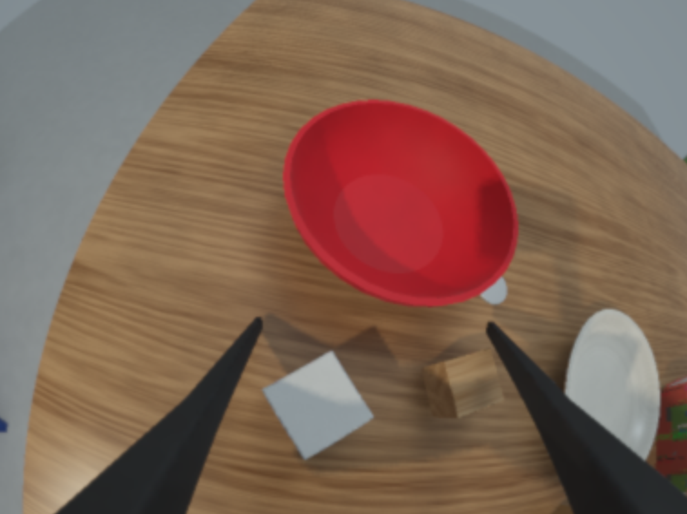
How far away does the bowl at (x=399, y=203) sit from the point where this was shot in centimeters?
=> around 17.9 cm
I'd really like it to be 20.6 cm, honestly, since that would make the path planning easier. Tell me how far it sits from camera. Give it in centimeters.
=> around 17.9 cm
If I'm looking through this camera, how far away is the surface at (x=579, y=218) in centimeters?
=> around 21.8 cm
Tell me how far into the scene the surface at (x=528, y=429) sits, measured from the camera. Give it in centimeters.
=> around 14 cm
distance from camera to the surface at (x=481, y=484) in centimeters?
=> around 12.5 cm
